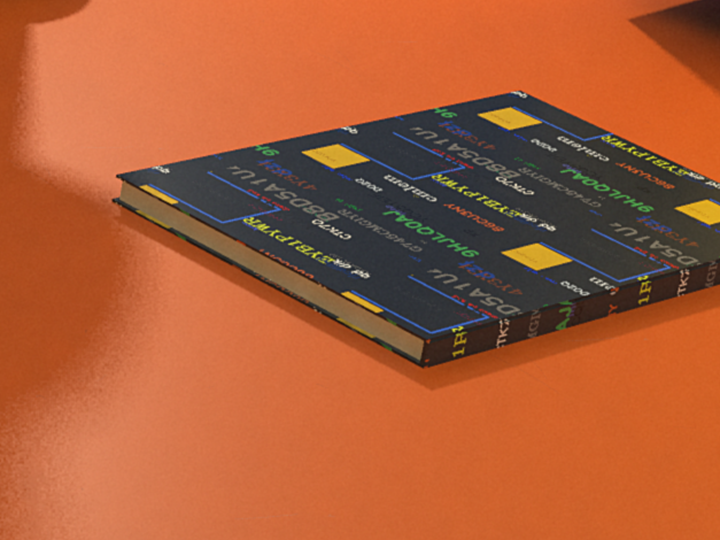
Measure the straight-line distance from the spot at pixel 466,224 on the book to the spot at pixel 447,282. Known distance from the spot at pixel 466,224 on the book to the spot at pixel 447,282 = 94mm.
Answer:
94mm.
